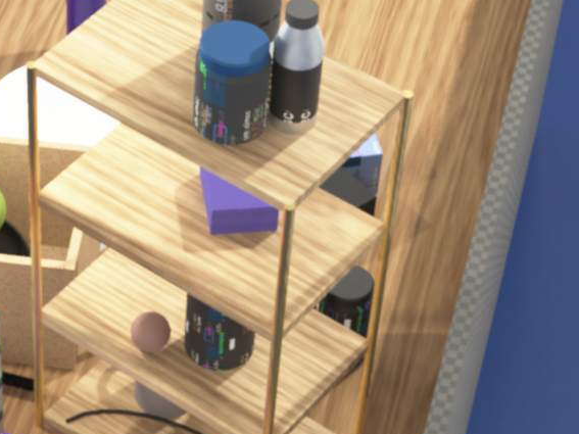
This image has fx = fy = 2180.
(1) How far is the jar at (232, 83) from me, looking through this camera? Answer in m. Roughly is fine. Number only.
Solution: 1.9
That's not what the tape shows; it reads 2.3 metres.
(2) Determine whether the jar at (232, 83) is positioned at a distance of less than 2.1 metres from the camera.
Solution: nope
